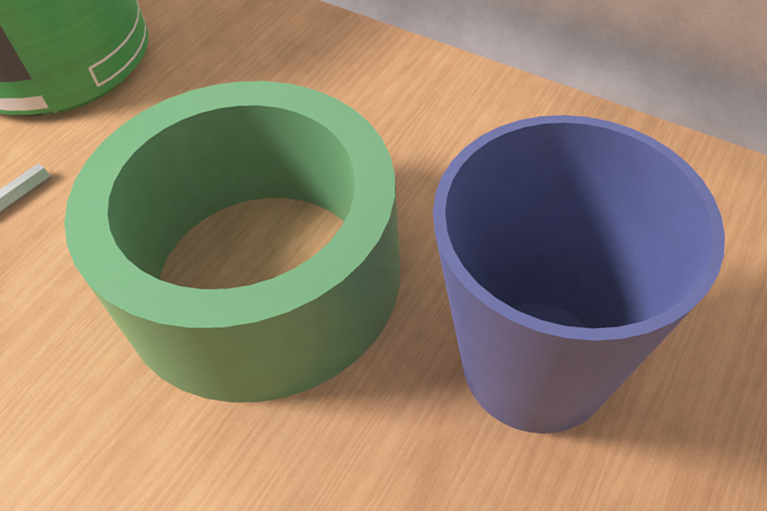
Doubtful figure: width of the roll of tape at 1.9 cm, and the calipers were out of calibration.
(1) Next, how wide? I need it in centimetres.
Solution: 9.9 cm
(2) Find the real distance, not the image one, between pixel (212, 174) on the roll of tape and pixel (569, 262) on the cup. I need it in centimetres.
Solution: 13.4 cm
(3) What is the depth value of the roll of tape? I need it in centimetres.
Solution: 26 cm
